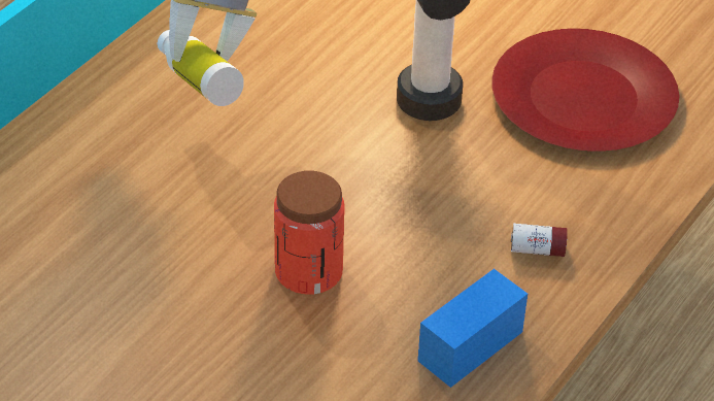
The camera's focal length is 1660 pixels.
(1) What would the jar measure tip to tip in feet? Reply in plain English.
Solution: About 0.5 ft, I think.
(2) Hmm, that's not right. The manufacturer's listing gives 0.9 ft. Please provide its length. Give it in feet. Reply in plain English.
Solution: It's 0.9 ft.
